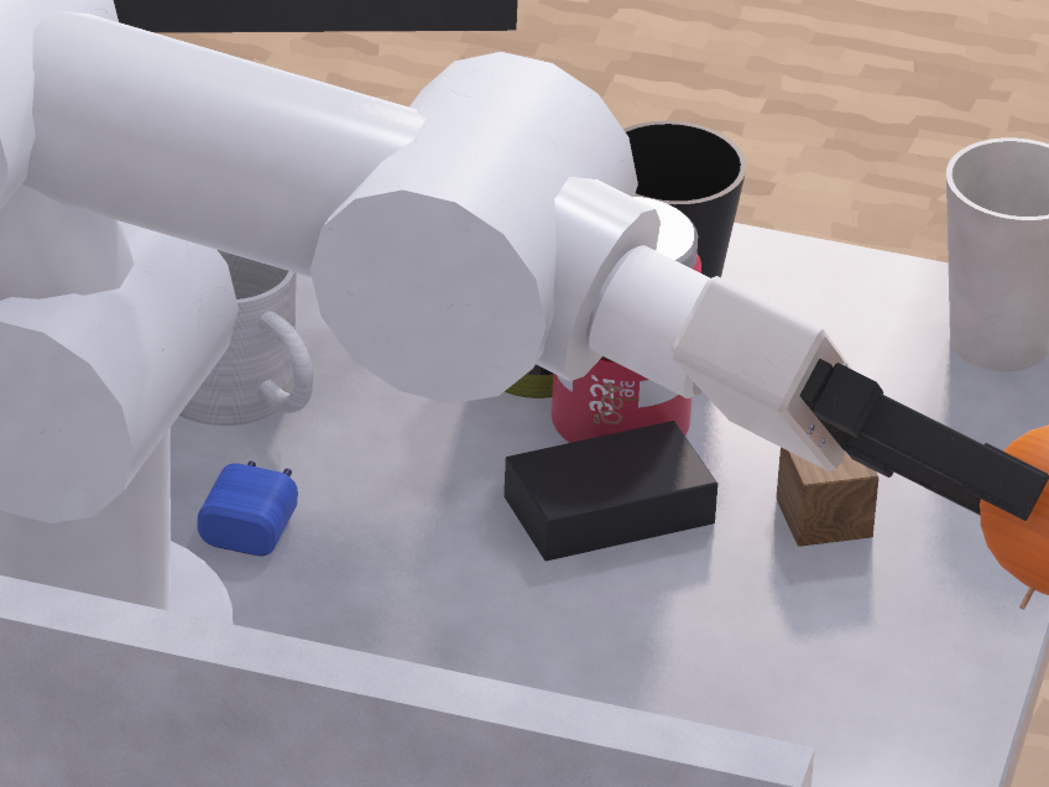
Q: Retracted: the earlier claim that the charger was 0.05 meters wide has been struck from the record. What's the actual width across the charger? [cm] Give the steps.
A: Depth ≈ 245.5 cm
Endpoints: (206, 498), (290, 515)
Span in the image = √((290 − 206)² + (515 − 498)²) = 86 px
Focal length ≈ 4960 px
Real span = depth × span in the image / focal length = 245.5 × 86 / 4960 = 4.3 cm
